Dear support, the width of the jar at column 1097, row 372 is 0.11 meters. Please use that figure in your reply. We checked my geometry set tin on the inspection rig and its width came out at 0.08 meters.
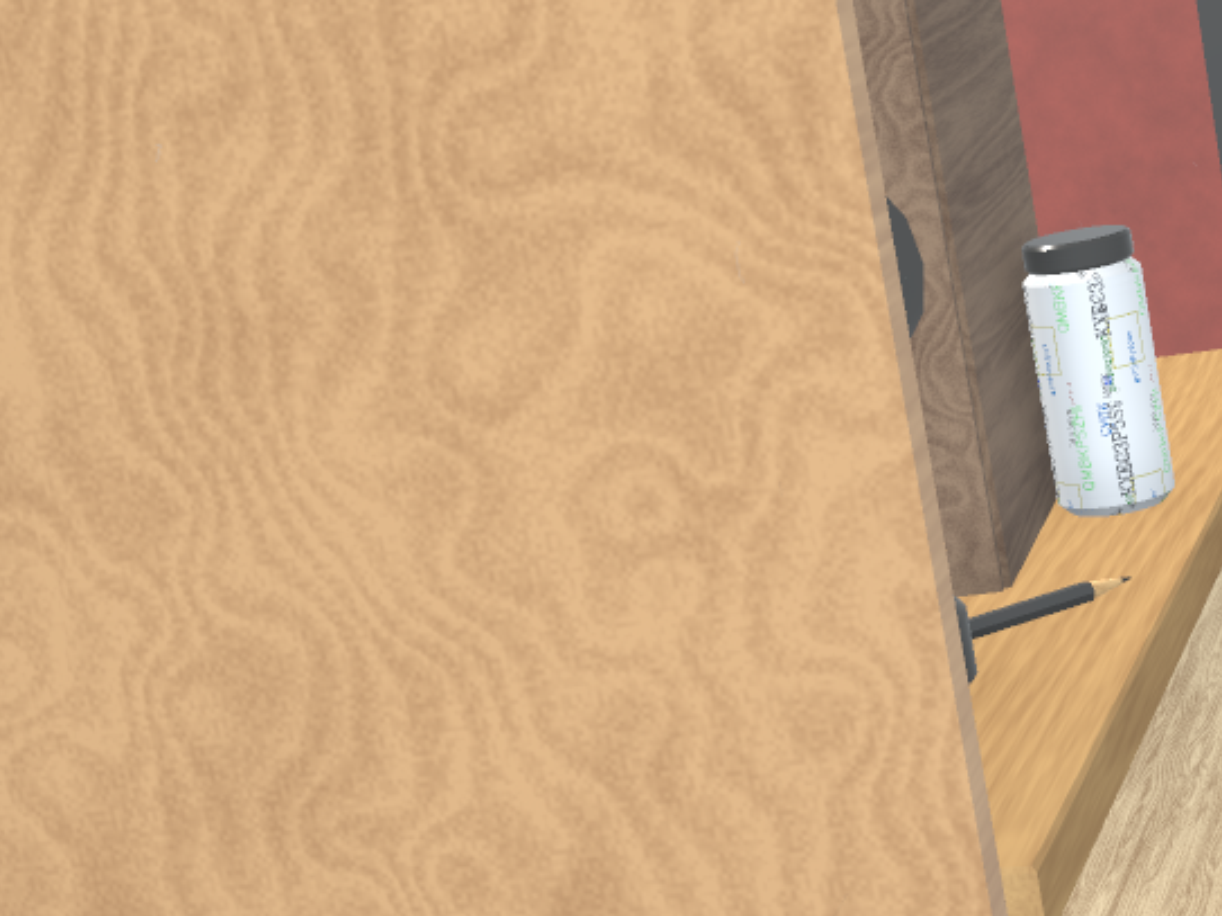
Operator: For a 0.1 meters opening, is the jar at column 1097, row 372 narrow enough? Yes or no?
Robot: no
